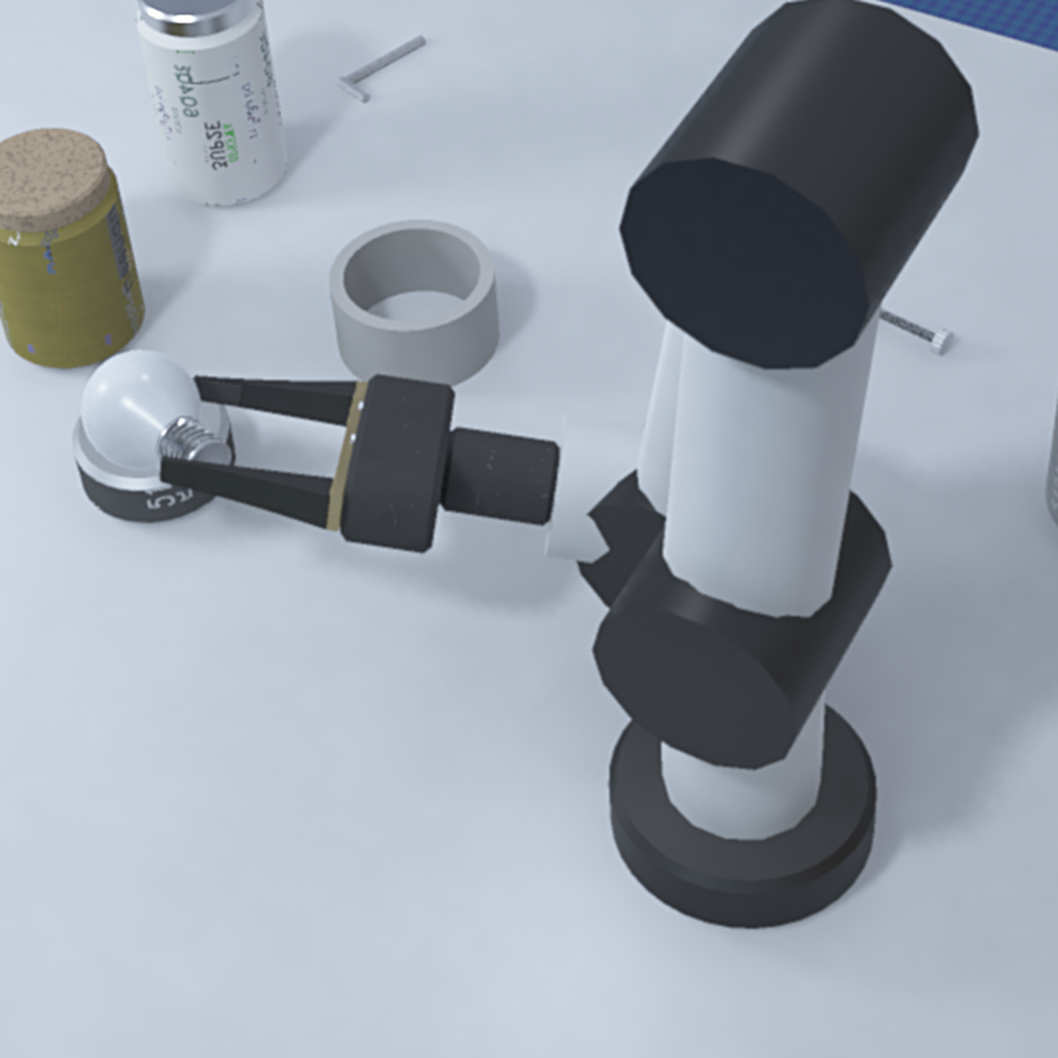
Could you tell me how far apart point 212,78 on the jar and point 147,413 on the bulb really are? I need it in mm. 318 millimetres
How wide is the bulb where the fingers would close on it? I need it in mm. 57 millimetres
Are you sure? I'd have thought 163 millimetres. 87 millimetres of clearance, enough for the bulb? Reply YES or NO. YES
